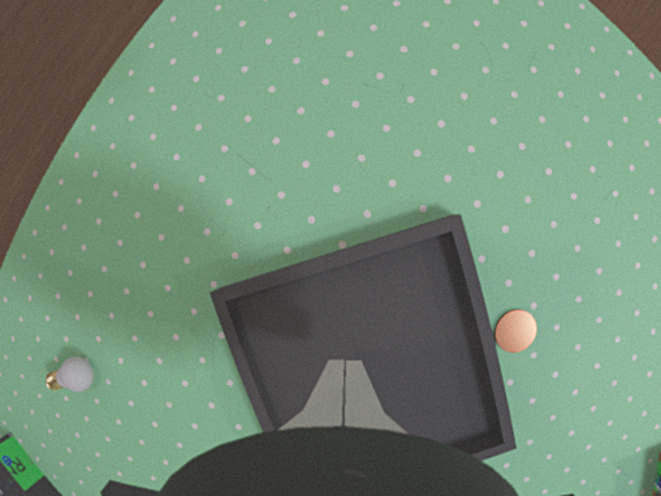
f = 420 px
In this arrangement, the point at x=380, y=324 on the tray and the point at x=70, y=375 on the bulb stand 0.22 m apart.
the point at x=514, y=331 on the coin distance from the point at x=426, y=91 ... 0.159 m
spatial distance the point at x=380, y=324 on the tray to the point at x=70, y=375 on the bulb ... 0.22 m
